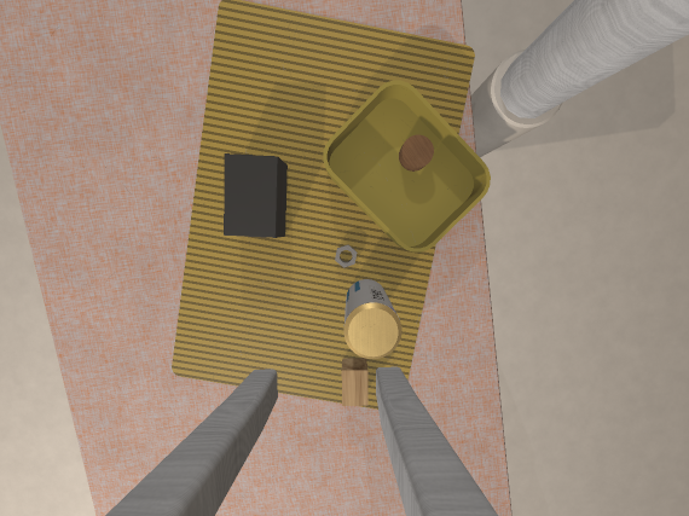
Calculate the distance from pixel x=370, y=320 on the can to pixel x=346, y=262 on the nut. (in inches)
5.1
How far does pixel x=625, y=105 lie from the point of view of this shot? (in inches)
40.9
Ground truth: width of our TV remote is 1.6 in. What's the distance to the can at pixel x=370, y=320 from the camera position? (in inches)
11
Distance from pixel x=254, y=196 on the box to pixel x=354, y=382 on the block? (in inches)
9.9
